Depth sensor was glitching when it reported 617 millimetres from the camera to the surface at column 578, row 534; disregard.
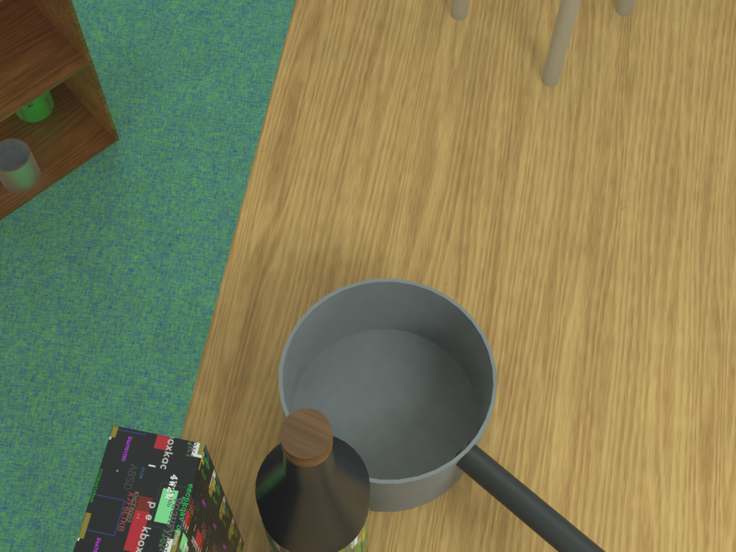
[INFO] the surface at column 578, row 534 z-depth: 810 millimetres
